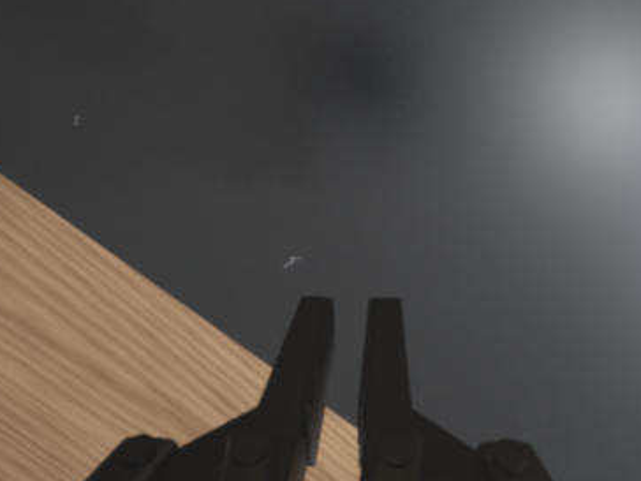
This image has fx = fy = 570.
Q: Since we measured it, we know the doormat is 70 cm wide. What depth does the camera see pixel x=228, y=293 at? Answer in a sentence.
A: The camera sees pixel x=228, y=293 at a depth of 18.2 cm.
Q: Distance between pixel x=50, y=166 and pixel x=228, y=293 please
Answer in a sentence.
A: Taking depth into account, pixel x=50, y=166 and pixel x=228, y=293 are 6 cm apart.
